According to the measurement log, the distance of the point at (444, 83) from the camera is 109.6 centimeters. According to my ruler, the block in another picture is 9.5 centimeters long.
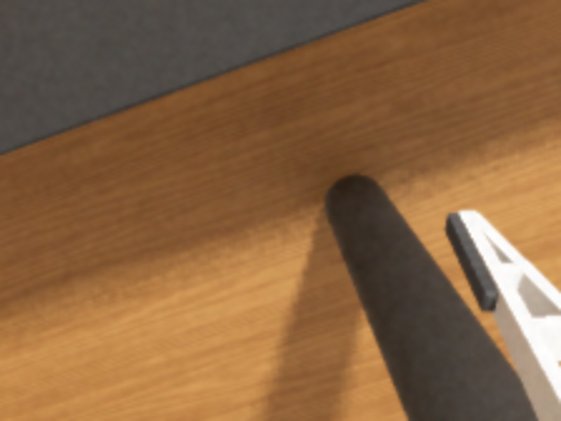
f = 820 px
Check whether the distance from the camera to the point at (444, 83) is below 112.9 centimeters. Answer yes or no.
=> yes
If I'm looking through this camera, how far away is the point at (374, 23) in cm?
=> around 106.9 centimeters
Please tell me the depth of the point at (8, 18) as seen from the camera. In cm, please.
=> around 31.2 centimeters
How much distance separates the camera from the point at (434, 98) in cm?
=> around 110.1 centimeters
